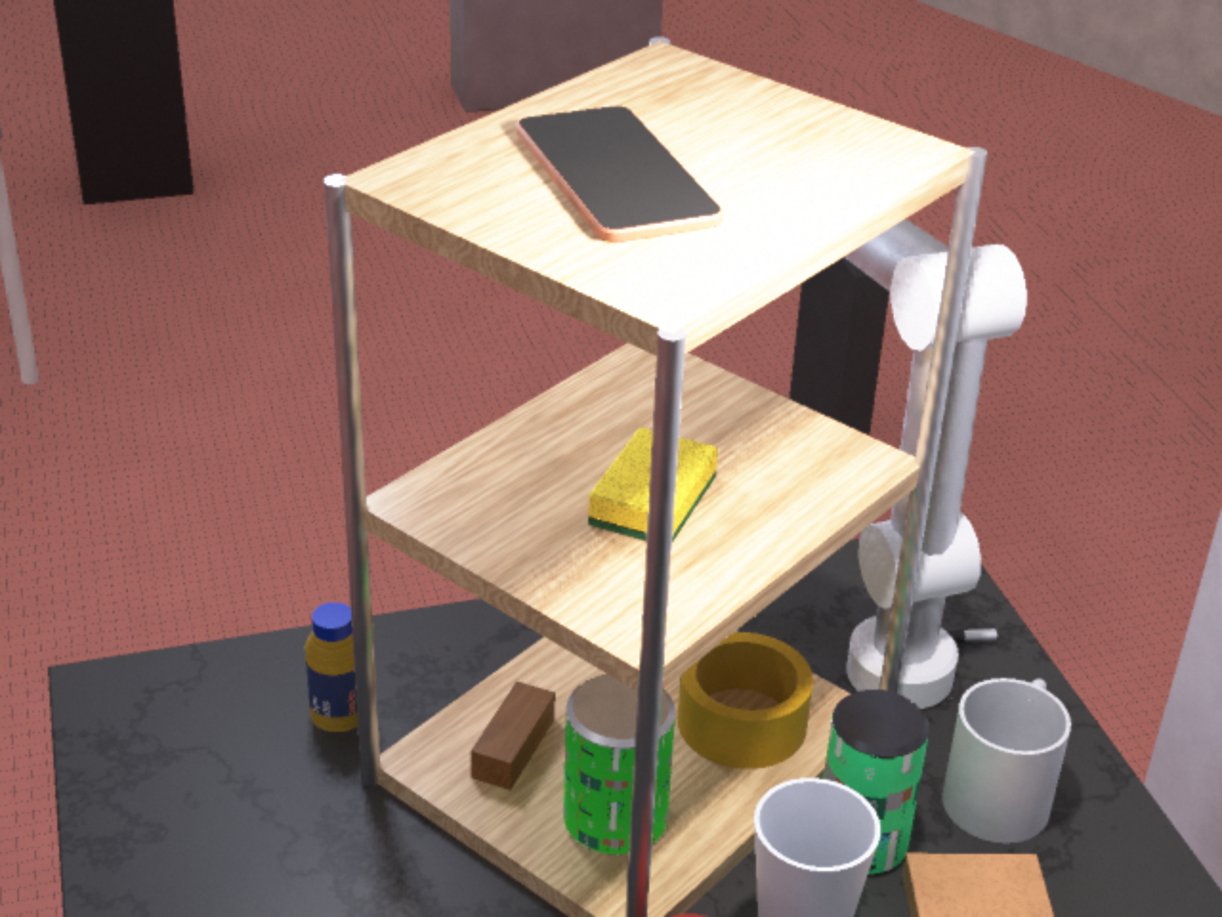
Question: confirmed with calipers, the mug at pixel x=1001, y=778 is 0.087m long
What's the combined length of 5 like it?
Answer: 0.435m

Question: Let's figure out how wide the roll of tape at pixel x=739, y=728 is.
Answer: 0.071m

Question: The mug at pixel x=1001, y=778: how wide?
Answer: 0.058m

